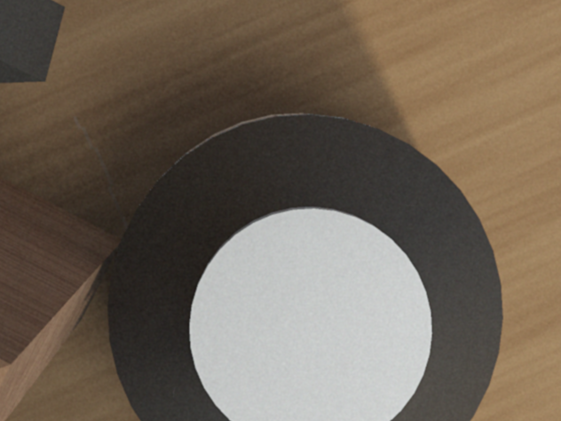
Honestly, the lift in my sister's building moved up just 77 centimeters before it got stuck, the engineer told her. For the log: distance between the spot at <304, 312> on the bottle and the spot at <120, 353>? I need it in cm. 5.3 centimeters
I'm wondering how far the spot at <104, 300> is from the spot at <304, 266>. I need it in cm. 16.7 centimeters
